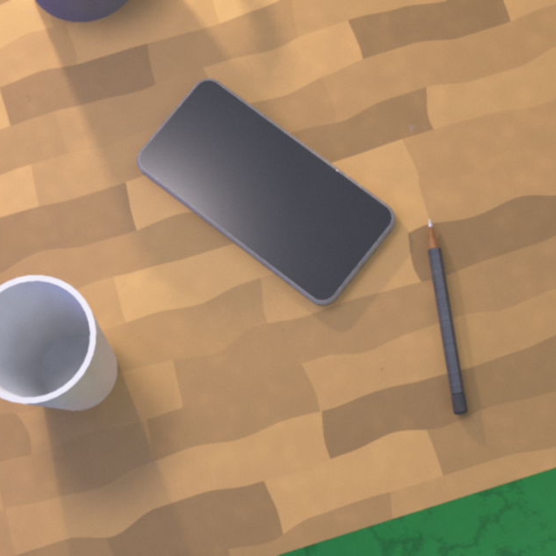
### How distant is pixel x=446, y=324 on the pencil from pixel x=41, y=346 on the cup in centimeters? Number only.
23.7

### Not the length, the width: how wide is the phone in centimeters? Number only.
7.3

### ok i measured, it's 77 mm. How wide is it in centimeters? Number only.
7.7

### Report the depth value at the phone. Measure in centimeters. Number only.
85.4

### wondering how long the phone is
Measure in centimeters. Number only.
16.1

